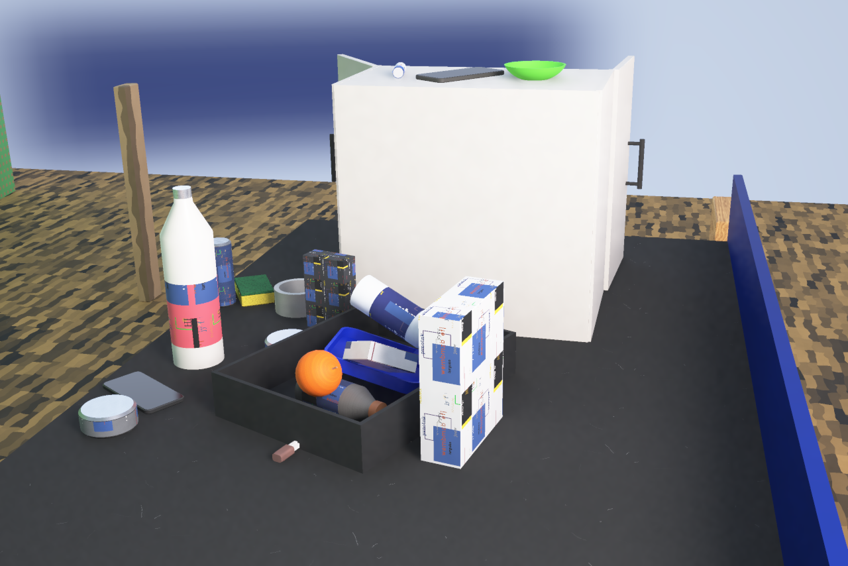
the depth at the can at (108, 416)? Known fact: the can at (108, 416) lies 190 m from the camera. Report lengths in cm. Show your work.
190 m can't be right, so I'll go by the picture.
Real size ≈ 8.3 cm
Edges: (79, 421), (137, 412)
Size in the image = sqrt((137 - 79)^2 + (421 - 412)^2) = 59 px
Focal length ≈ 980 px
Depth = focal length * real size / size in the image = 980 * 8.3 / 59 = 137.9 cm
